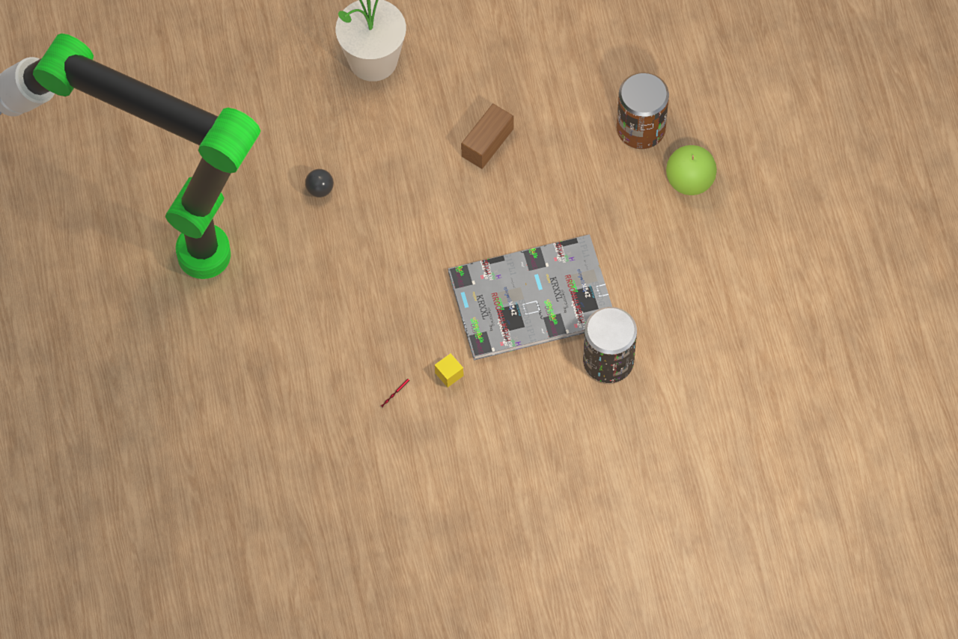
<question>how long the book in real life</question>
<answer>It's 0.22 m long.</answer>
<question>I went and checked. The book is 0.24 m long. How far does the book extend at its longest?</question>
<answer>You said it's 0.24 m.</answer>
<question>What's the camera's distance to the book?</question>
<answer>5.07 m from the camera.</answer>
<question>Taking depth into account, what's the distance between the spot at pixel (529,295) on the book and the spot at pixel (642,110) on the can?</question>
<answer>I get 0.35 m.</answer>
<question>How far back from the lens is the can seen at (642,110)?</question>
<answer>5.09 m from the camera.</answer>
